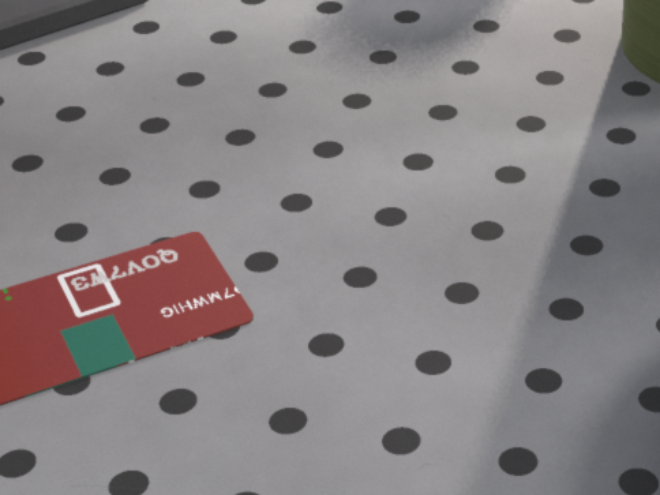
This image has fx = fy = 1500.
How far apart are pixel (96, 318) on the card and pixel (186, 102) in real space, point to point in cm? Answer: About 13.1 cm.
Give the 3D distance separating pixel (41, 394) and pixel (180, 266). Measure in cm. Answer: About 6.9 cm.
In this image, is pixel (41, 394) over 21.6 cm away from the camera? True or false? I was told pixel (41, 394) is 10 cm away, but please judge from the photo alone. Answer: True.
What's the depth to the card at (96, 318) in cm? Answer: About 49.1 cm.
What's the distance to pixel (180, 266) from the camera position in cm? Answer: About 50.9 cm.
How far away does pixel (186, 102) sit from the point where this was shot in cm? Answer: About 59.3 cm.
